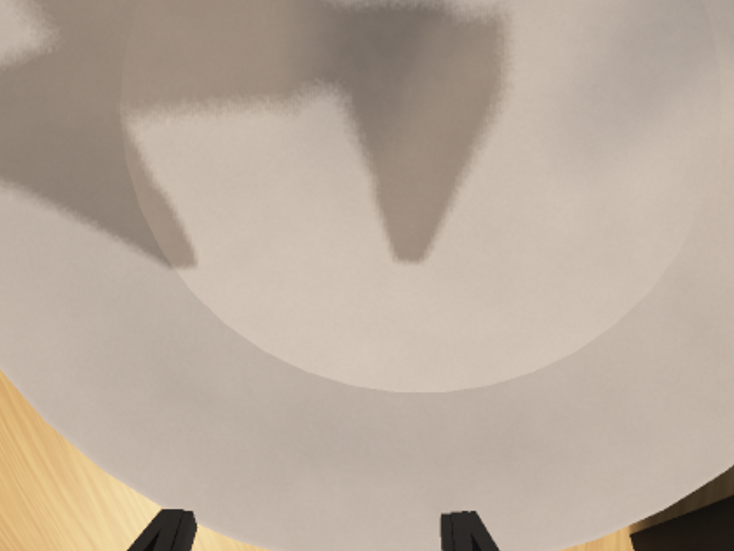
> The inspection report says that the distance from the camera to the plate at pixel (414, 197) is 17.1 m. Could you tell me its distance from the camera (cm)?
I think there's been a mix-up: it looks like 17.1 cm, not 17.1 m.
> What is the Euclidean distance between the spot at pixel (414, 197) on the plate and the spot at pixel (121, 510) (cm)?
approximately 15.5 cm
